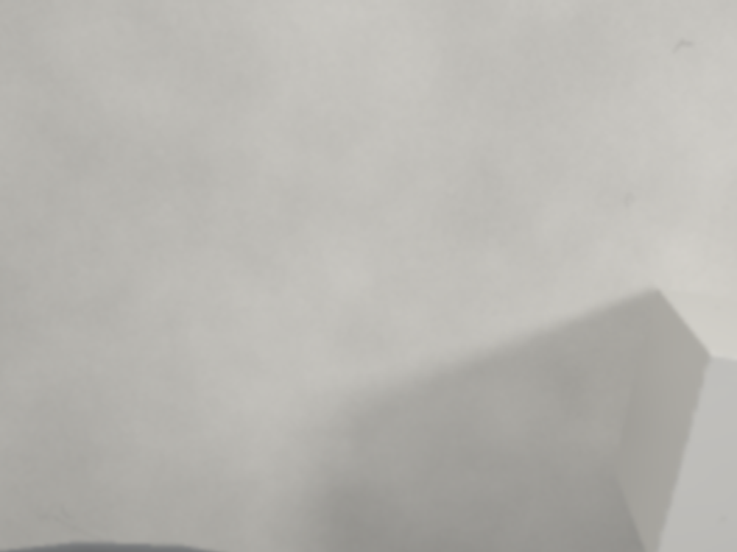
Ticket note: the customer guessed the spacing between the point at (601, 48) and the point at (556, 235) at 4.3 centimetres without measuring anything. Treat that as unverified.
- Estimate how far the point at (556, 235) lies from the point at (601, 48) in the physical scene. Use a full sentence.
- Taking depth into account, the point at (601, 48) and the point at (556, 235) are 3.7 centimetres apart.
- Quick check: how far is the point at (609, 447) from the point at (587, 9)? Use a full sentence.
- From the point at (609, 447) to the point at (587, 9) it is 9.1 centimetres.
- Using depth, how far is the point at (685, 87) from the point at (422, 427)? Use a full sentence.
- Measured point to point, the point at (685, 87) and the point at (422, 427) are 8.8 centimetres apart.
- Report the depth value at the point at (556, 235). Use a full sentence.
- The distance between the lens and the point at (556, 235) is 20 centimetres.
